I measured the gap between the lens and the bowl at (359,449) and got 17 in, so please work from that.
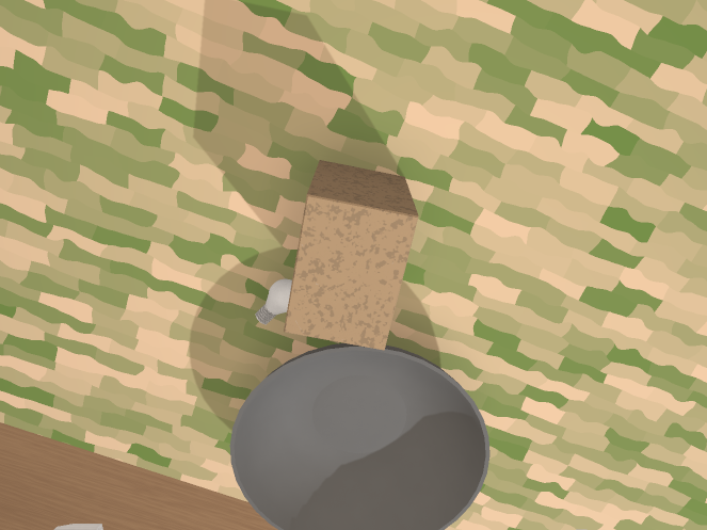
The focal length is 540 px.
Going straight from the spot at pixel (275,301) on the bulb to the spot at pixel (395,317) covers 3.5 in.
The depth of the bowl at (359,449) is 17 in.
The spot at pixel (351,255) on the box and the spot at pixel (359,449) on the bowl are 8.6 in apart.
